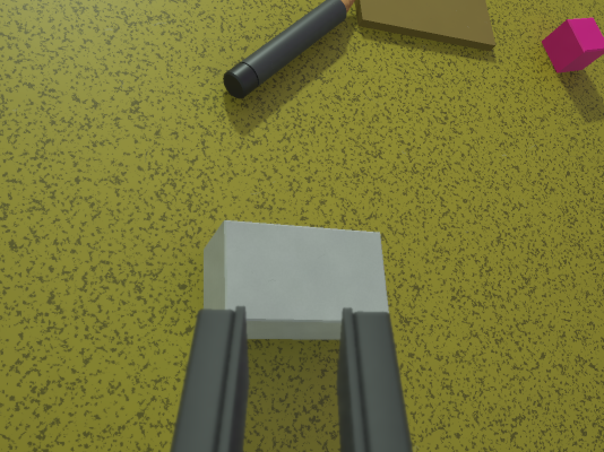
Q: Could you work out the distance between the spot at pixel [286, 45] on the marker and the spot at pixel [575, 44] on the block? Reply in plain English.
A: Straight line: 22cm.
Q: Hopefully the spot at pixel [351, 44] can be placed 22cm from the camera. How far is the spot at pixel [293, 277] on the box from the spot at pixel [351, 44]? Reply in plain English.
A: approx 18cm
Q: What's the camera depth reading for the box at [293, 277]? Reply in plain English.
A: Maybe 26cm.
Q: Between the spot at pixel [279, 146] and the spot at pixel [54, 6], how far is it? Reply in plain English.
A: approx 14cm
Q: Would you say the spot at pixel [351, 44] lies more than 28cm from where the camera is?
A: Yes.
